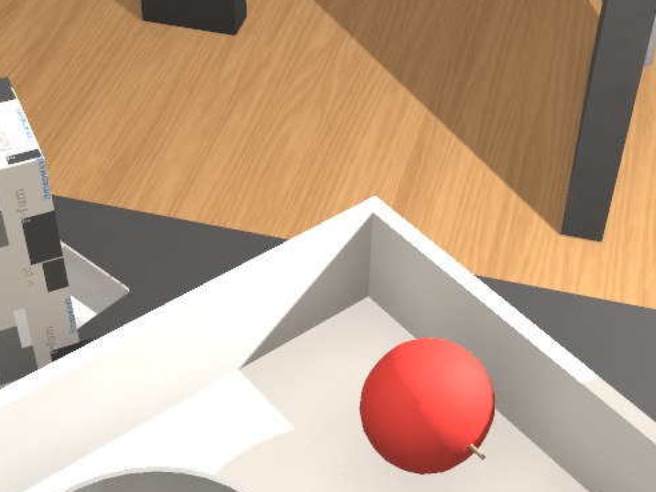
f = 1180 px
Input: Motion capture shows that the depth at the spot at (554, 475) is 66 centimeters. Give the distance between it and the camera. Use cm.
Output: The spot at (554, 475) sits 66 centimeters from the camera.
